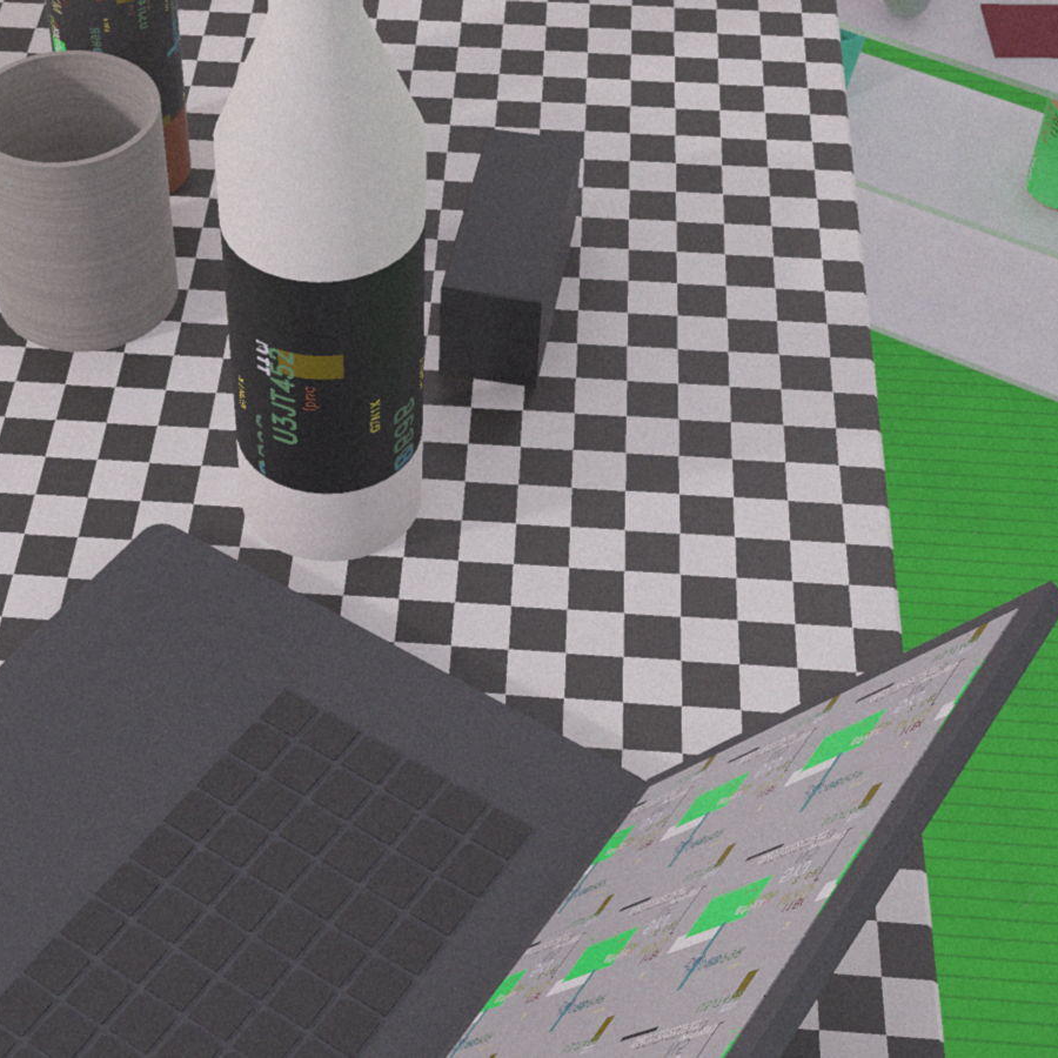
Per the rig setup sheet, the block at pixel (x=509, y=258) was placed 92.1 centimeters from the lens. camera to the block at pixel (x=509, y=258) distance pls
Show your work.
Depth ≈ 92.1 cm (from the question)
No estimate is needed, so the answer is 92.1 cm.
